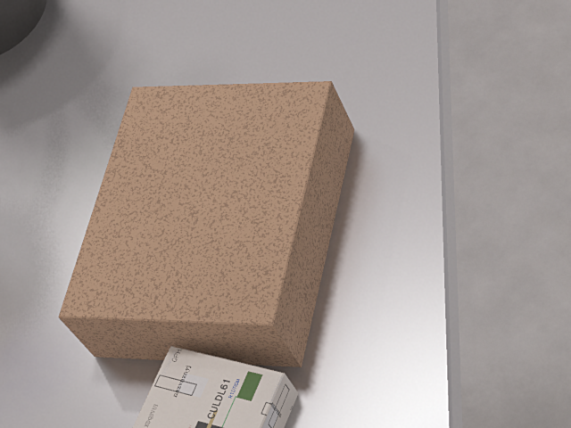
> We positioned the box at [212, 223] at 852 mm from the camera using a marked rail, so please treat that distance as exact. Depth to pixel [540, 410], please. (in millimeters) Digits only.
1711
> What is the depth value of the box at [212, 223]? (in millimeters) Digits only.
852
